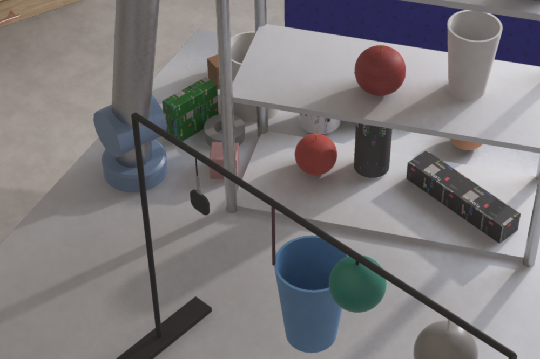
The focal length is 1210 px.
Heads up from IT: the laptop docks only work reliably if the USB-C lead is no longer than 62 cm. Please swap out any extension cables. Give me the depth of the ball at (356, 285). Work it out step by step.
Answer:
Actual size: about 5.4 cm
Edges: (331, 273), (378, 303)
Apparent size = sqrt((378 - 331)^2 + (303 - 273)^2) = 56 px
Depth = focal length * actual size / apparent size = 1210 * 5.4 / 56 = 116.7 cm
